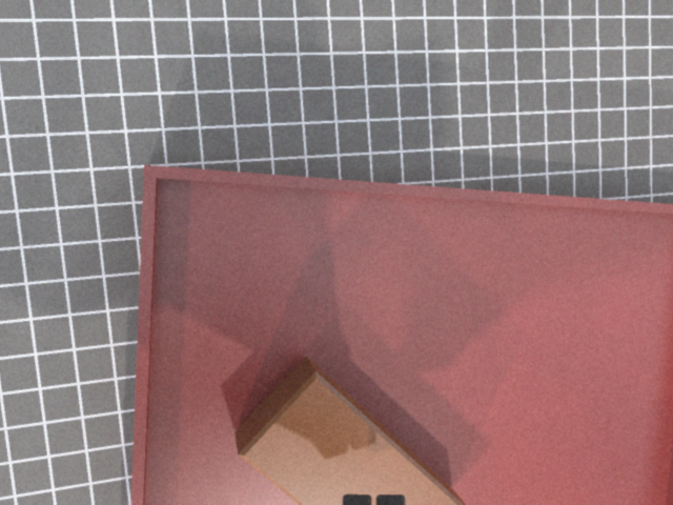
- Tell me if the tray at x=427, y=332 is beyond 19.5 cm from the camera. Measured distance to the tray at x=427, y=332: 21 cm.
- Yes.
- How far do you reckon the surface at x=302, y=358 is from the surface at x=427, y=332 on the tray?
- 4.1 cm.
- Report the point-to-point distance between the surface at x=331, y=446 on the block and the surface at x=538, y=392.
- 7.8 cm.
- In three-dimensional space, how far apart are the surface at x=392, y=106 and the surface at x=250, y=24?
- 4.8 cm.
